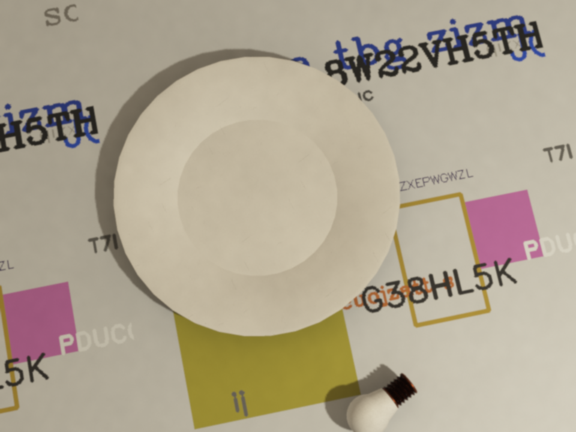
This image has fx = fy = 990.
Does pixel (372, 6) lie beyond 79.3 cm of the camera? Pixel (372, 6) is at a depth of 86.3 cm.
Yes.
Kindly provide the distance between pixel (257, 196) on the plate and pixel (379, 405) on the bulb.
19.8 cm.
